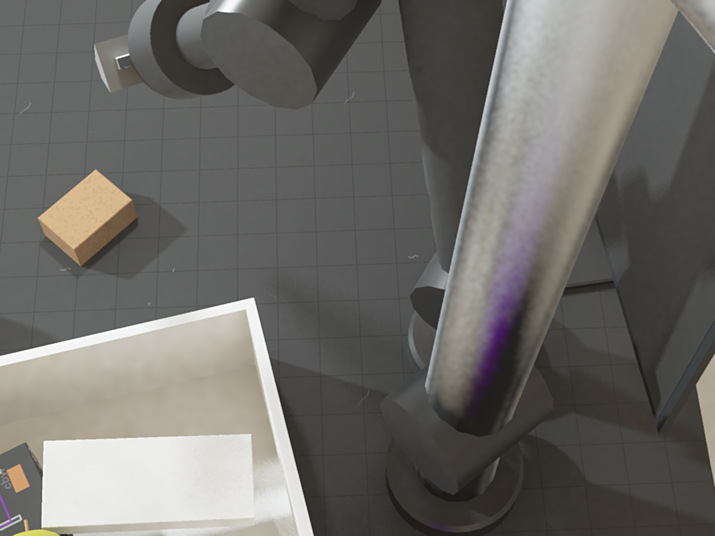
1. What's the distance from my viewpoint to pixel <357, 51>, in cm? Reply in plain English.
136.2 cm from the camera.
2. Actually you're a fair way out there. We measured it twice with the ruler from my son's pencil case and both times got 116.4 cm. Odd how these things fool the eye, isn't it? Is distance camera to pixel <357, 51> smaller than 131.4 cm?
yes
